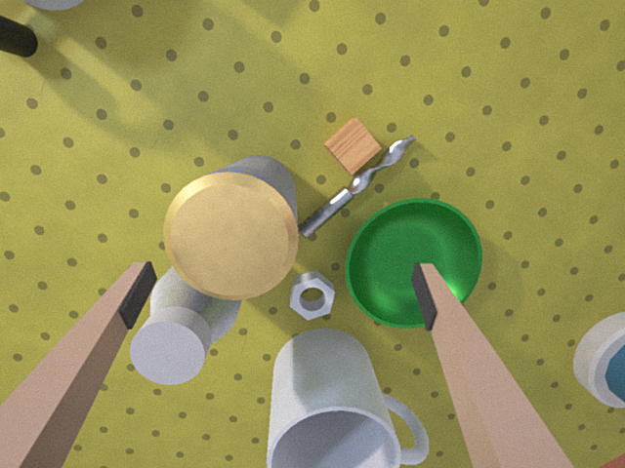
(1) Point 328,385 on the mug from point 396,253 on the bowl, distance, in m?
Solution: ~0.113 meters
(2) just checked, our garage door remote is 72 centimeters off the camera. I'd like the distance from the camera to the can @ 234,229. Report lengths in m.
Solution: It's 0.132 meters away.
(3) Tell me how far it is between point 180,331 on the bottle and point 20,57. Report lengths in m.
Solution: Roughly 0.228 meters.
